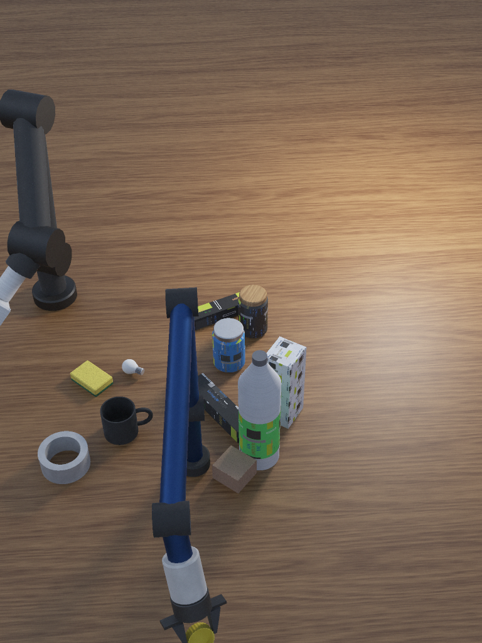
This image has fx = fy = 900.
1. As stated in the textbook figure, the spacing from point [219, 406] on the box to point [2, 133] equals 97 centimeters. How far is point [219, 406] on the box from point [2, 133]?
97 centimeters
